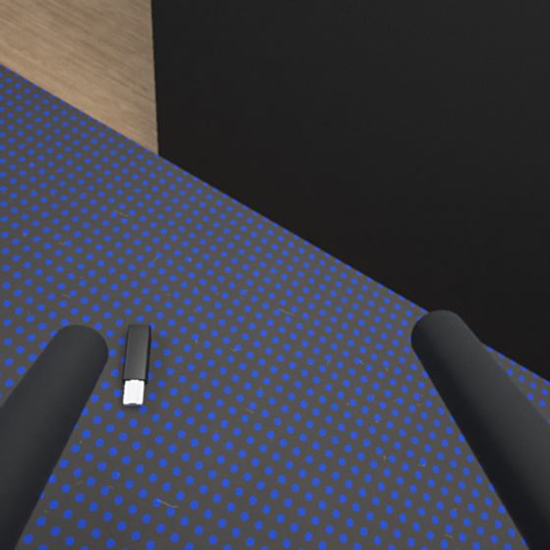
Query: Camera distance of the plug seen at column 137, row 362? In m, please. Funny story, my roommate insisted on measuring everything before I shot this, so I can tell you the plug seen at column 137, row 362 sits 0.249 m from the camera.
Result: 0.249
